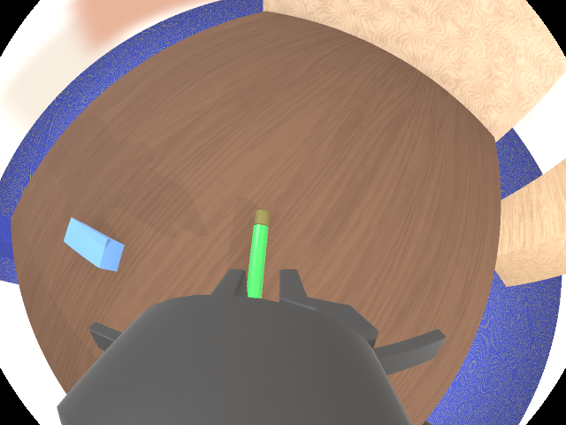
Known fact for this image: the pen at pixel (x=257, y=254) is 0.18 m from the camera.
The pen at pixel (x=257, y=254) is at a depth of 0.18 m.
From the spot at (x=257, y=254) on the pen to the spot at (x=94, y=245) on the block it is 0.19 m.
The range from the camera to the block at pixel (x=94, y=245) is 0.15 m.
